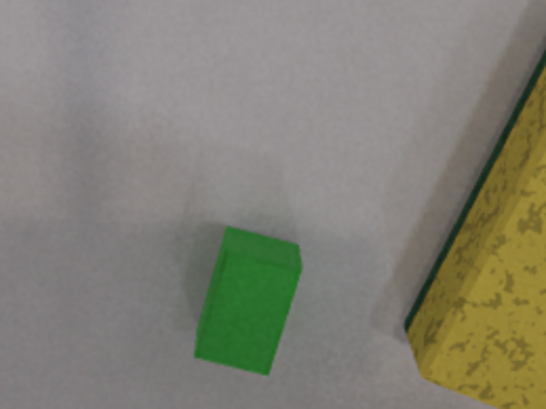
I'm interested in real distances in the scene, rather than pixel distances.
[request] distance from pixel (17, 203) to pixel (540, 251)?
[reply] 14.8 cm.
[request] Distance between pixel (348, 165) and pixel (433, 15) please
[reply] 4.8 cm.
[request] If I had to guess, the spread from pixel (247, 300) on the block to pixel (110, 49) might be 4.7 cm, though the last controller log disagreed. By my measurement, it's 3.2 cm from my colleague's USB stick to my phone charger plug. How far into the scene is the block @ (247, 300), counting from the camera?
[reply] 30 cm.
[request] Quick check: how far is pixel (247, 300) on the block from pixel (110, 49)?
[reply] 8 cm.
